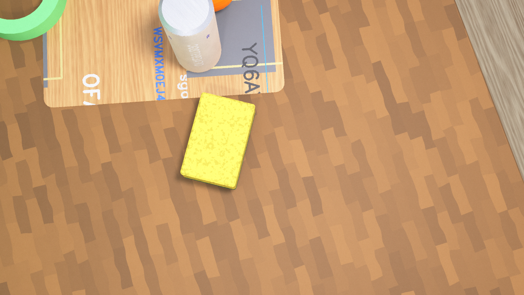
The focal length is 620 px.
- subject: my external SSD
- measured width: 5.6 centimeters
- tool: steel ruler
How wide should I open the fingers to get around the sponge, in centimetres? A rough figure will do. 6
